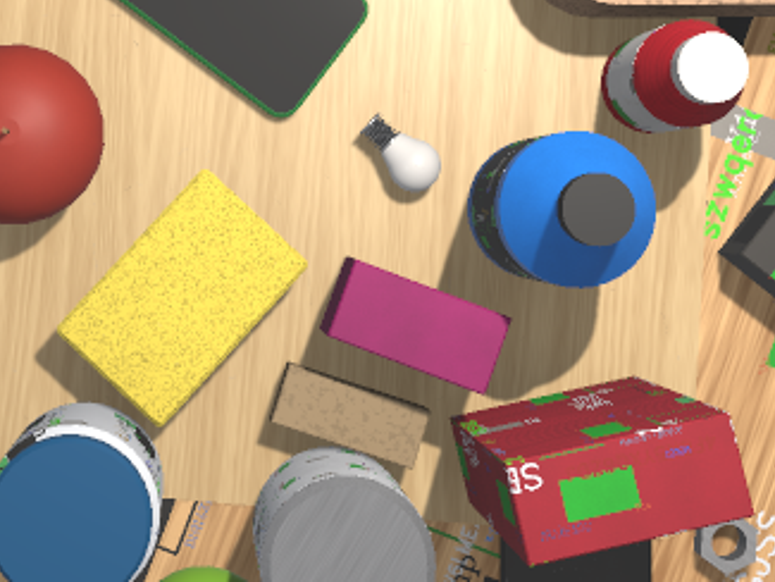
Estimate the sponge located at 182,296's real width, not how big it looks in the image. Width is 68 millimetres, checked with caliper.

68 millimetres.

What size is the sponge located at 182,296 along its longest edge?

102 millimetres.

